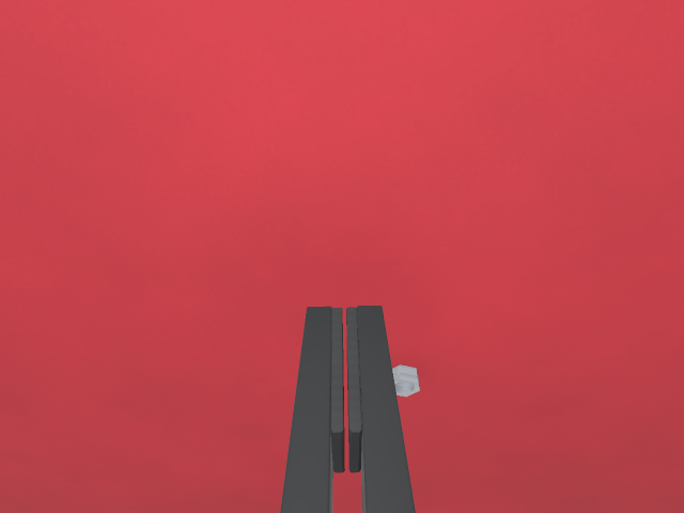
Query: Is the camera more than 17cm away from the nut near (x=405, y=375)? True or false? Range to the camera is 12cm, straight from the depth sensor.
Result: False
